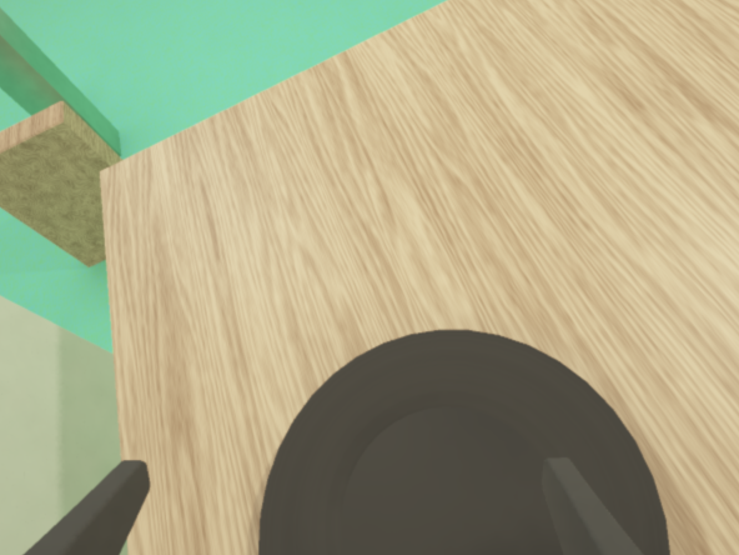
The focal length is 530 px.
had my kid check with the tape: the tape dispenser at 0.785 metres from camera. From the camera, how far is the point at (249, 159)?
0.599 metres

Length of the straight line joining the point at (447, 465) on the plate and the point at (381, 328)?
0.125 metres

